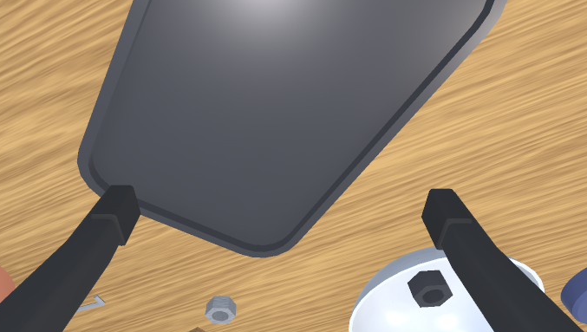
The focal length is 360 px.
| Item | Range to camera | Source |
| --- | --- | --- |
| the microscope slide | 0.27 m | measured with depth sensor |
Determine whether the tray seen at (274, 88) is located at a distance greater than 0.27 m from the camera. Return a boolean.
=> False
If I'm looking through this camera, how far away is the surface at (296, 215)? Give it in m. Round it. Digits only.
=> 0.29
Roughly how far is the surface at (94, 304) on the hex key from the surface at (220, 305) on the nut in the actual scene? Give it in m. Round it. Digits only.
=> 0.12
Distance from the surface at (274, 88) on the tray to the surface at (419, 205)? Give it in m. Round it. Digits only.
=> 0.16
